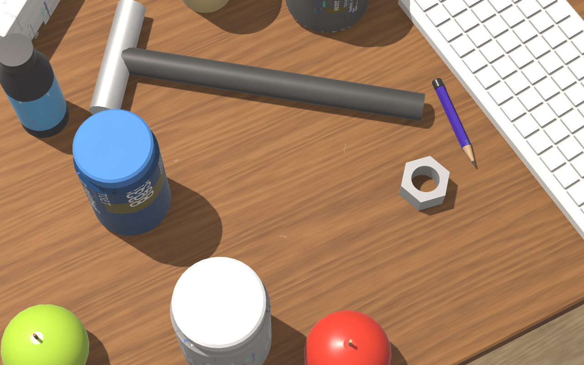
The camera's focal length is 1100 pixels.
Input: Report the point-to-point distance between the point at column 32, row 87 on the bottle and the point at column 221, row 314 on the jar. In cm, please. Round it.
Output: 26
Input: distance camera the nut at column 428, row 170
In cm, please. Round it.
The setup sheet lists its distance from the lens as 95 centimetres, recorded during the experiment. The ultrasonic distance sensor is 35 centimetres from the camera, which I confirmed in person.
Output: 95
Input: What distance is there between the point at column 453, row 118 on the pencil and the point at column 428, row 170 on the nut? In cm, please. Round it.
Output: 6
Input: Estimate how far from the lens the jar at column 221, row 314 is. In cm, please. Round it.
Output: 79
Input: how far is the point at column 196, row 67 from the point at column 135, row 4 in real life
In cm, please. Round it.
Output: 9
